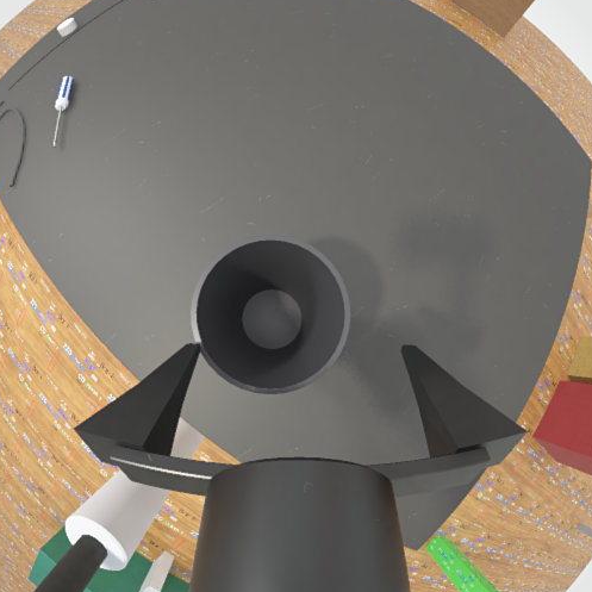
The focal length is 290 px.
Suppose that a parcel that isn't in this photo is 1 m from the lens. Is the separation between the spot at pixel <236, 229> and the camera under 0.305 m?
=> yep
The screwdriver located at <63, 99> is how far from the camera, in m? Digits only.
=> 0.248
